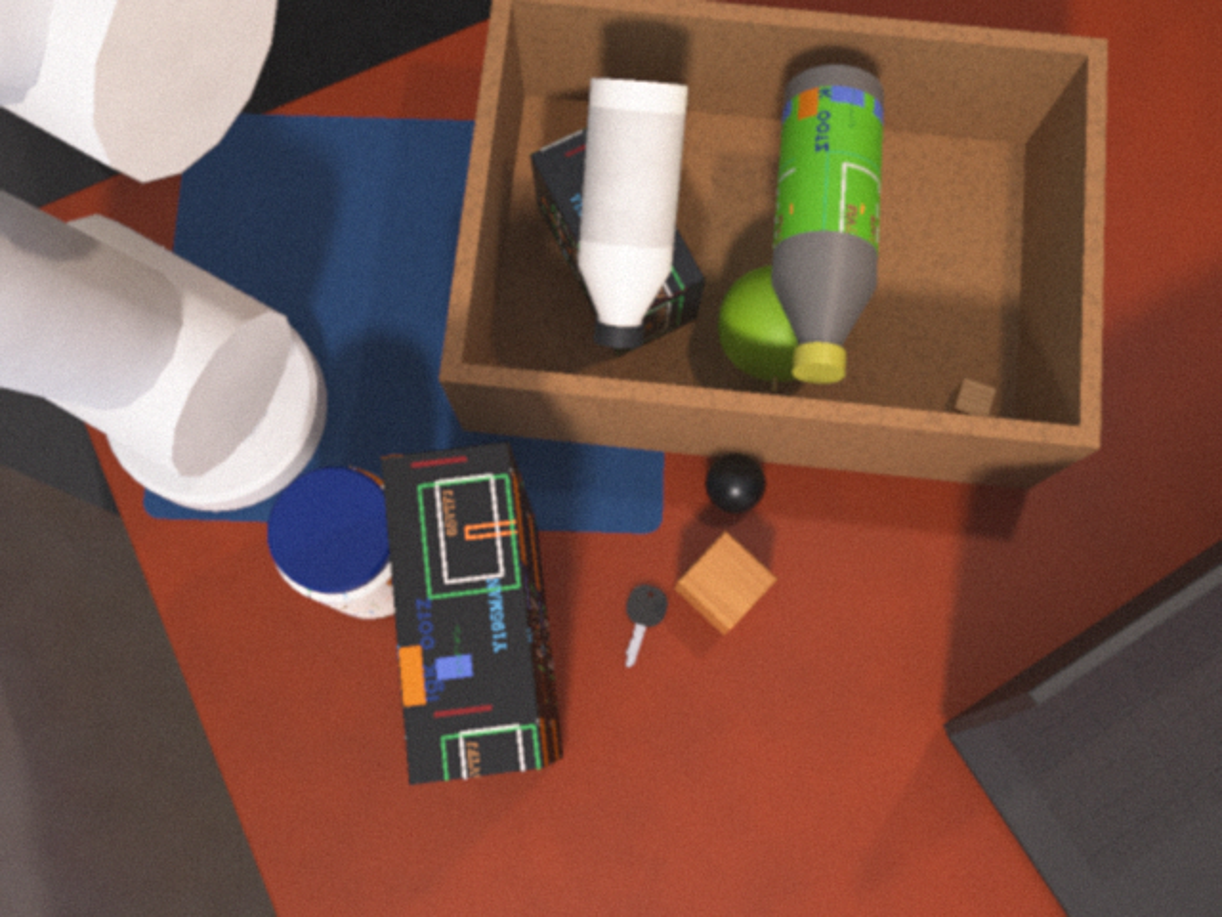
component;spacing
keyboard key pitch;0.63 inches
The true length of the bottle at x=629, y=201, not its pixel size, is 6 inches.
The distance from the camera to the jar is 26.5 inches.
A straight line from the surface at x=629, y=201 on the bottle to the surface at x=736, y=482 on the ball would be 7.6 inches long.
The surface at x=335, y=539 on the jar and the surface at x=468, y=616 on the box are 5.6 inches apart.
